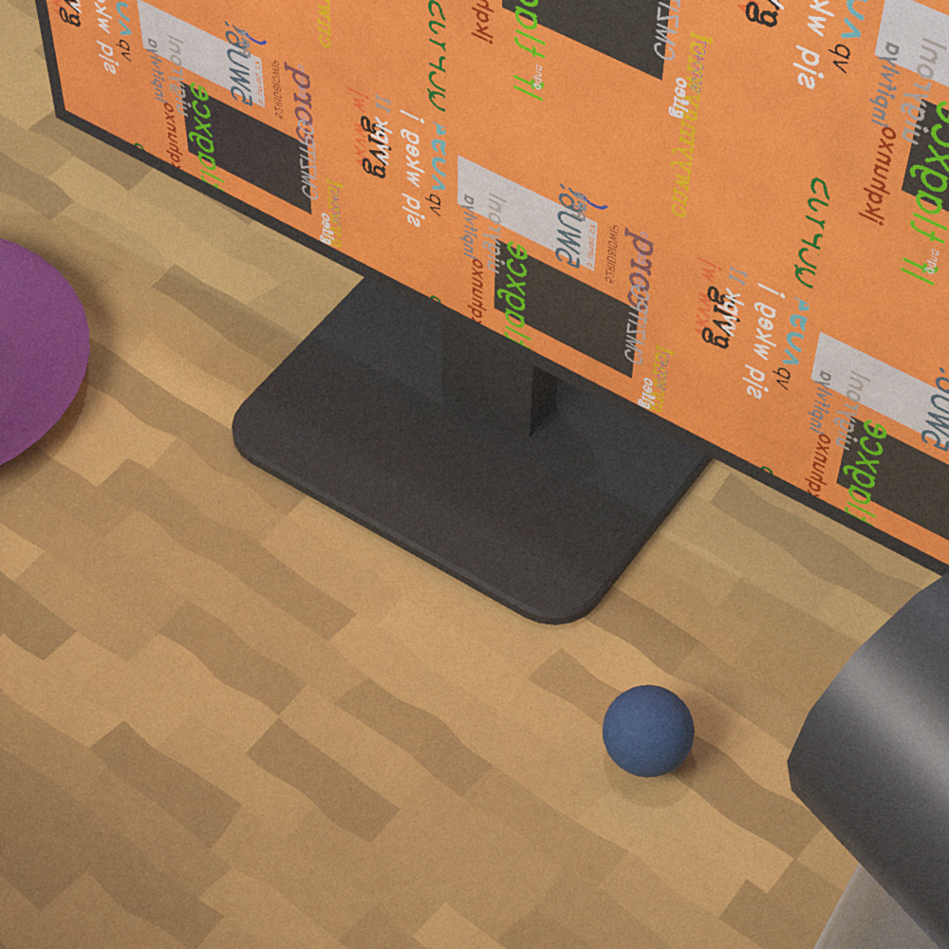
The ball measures 4.2cm across.
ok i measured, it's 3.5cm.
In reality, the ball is 3.5cm wide.
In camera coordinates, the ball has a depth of 87cm.
